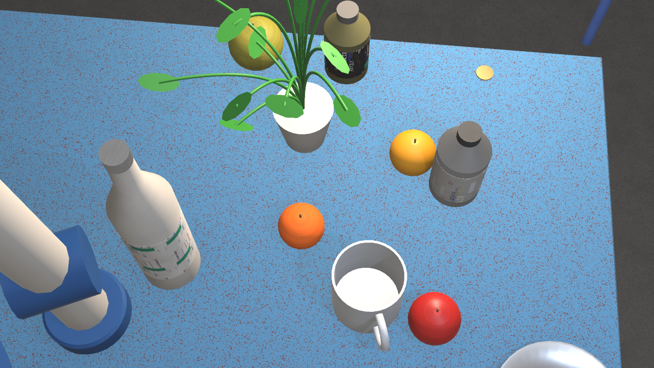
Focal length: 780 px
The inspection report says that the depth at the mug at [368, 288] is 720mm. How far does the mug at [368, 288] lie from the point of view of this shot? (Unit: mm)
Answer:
That's 720mm.
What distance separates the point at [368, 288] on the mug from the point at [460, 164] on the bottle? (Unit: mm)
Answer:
I get 141mm.
